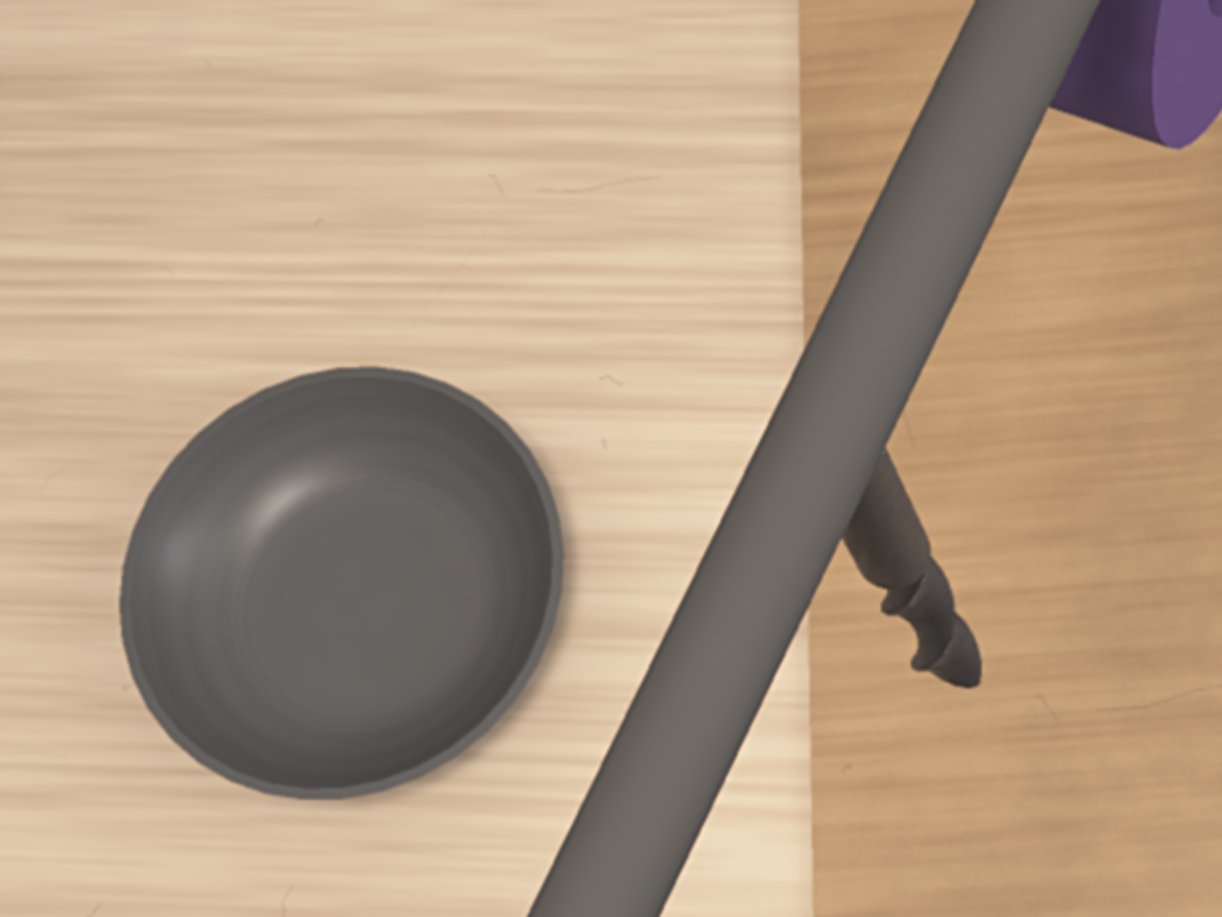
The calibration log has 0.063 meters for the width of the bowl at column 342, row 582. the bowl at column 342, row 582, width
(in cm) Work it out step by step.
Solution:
Physical size ≈ 6.3 cm, as given
Answer: 6.3 cm
